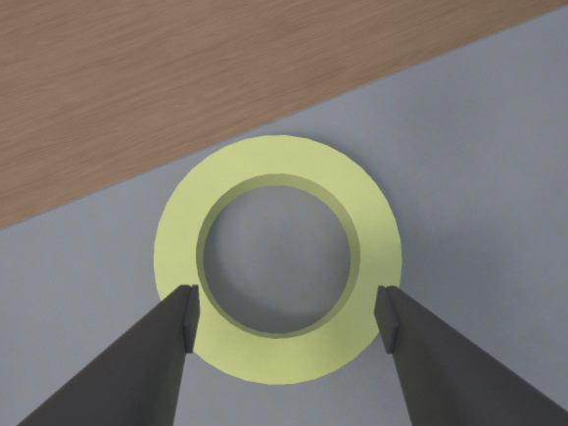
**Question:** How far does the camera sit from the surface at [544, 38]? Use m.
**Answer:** 0.255

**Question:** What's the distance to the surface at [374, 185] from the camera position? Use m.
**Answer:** 0.211

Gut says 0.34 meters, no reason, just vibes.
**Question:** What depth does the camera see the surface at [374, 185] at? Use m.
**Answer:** 0.211

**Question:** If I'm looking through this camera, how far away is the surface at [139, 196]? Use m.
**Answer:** 0.23

